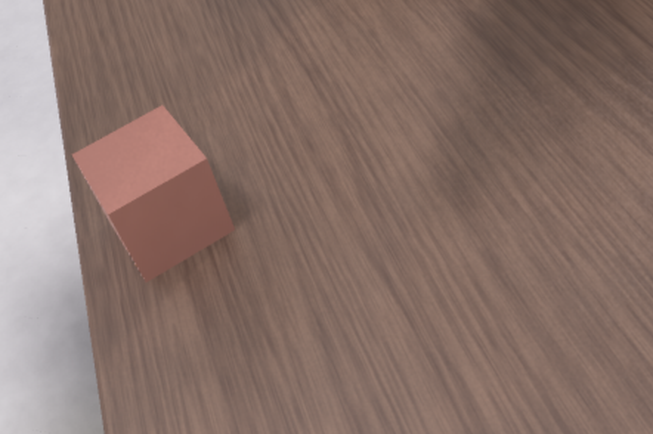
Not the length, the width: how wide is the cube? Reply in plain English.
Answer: The width of the cube is 3.5 centimetres.
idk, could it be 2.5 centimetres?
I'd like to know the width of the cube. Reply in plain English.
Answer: The cube measures 3.5 centimetres across.
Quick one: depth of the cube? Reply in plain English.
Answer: The range from the camera to the cube is 24.1 centimetres.
